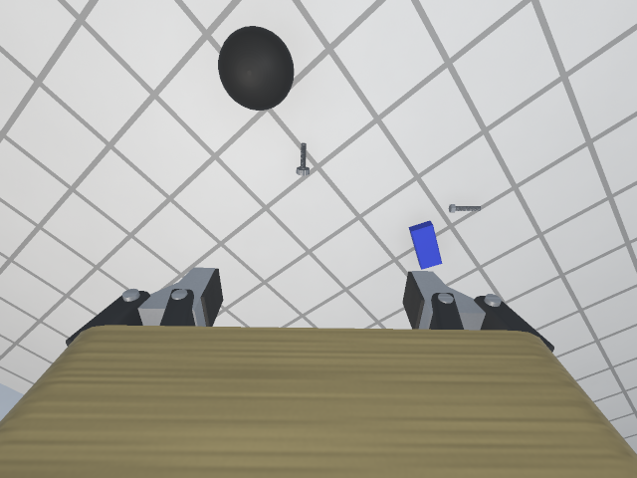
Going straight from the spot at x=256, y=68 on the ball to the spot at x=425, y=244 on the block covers 6.9 in.
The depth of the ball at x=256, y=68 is 6.5 in.
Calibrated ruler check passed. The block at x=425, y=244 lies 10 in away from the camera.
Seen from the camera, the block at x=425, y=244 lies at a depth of 10 in.
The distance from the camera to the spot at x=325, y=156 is 9 in.
